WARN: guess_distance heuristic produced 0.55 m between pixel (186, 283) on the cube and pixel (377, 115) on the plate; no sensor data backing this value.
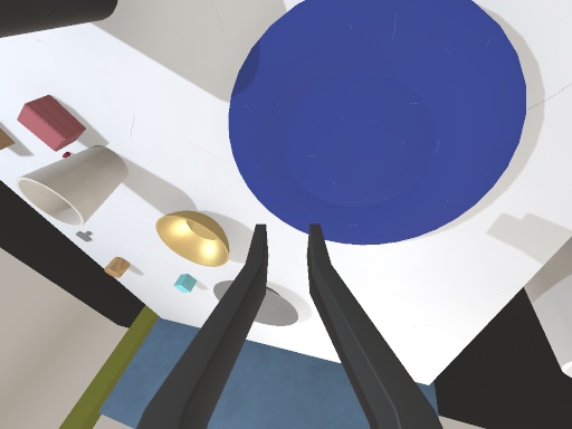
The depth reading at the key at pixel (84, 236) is 0.47 m.
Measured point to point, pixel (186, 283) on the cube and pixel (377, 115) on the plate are 0.44 m apart.
